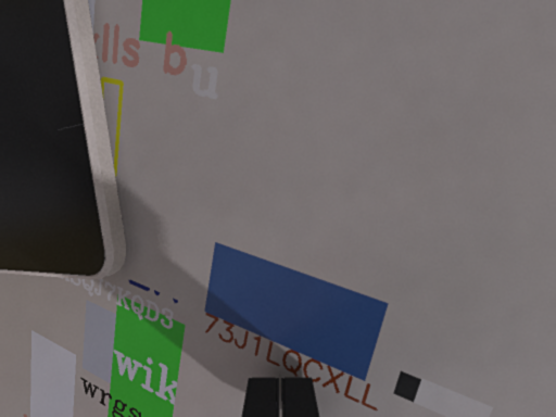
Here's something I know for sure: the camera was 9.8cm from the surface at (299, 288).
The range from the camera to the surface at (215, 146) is 10cm.
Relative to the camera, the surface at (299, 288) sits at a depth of 9.8cm.
